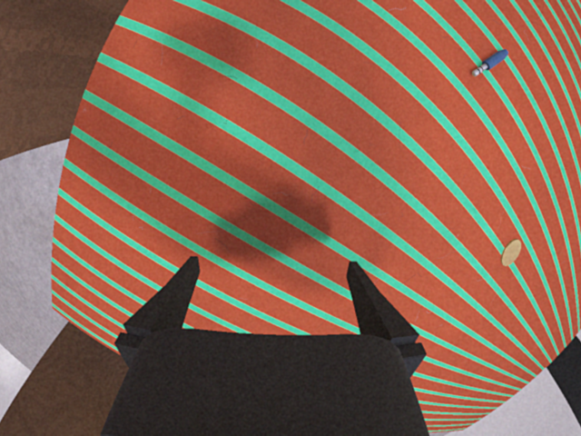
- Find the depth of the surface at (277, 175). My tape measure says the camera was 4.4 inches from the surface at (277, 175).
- The depth is 4.4 inches.
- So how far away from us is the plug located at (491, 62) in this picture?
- The camera is 3.3 inches from the plug located at (491, 62).
